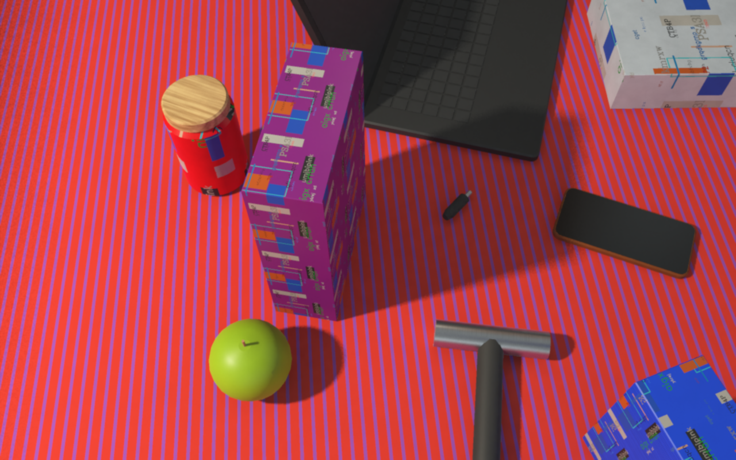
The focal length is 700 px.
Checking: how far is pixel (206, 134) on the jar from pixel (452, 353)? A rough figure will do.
About 33 centimeters, straight-line.
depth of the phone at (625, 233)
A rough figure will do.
The depth is 75 centimeters.
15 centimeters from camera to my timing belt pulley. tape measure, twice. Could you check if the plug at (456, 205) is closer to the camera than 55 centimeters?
no
